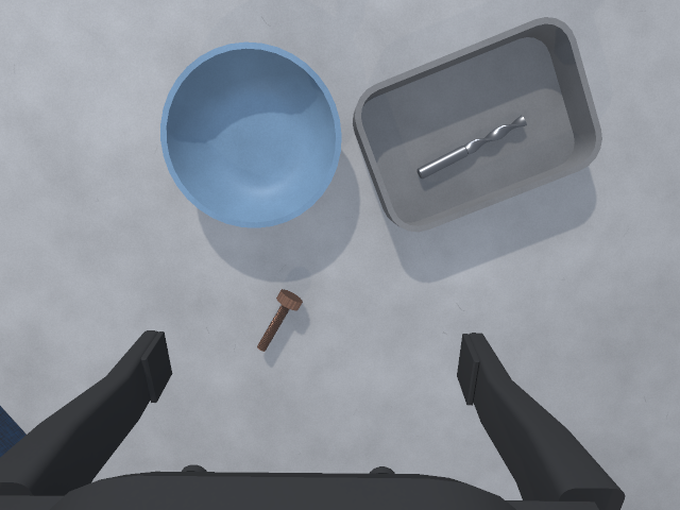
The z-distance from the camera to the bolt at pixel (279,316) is 0.255 m.
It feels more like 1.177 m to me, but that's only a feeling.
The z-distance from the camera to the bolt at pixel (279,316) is 0.255 m.
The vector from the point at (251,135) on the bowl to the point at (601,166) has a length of 0.2 m.
